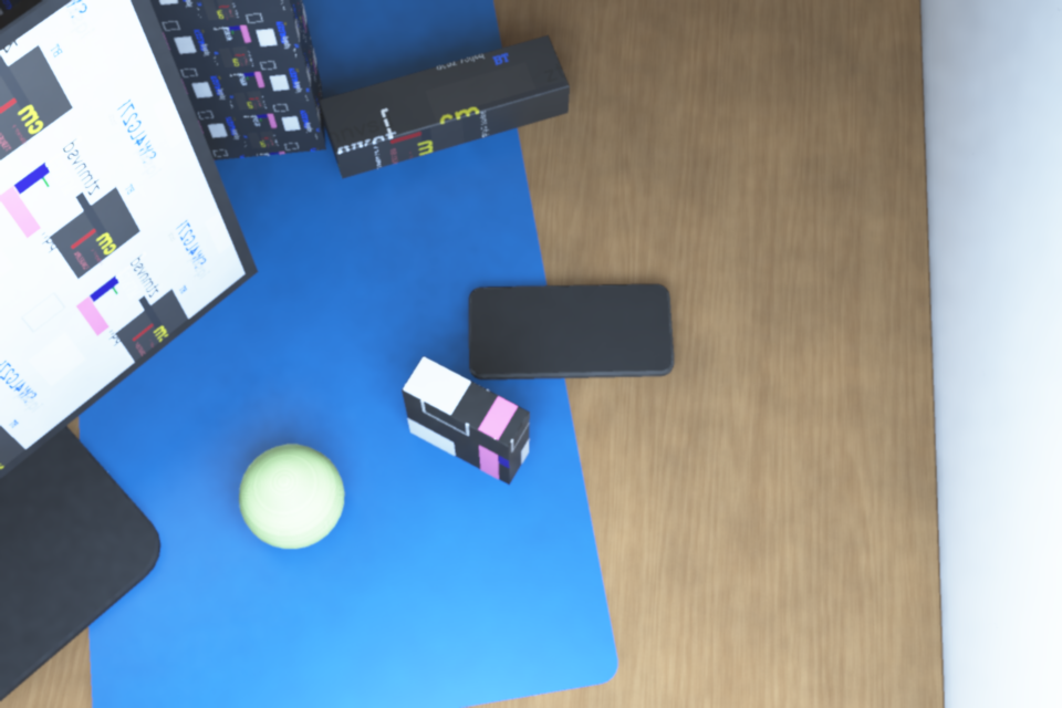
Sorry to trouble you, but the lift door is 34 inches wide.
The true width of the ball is 2.5 inches.
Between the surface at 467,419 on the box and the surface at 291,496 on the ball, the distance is 4.7 inches.
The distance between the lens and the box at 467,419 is 33.8 inches.
